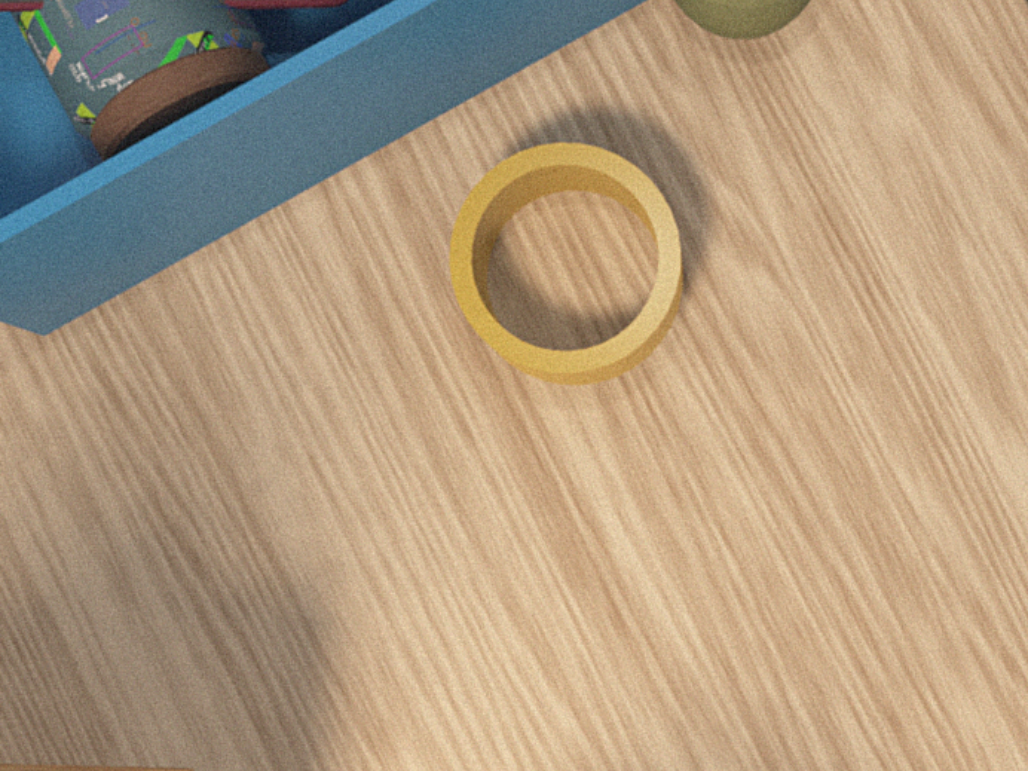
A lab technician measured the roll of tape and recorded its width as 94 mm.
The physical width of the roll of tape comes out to 94 mm.
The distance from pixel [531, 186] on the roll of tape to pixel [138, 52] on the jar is 155 mm.
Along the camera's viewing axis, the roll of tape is 674 mm out.
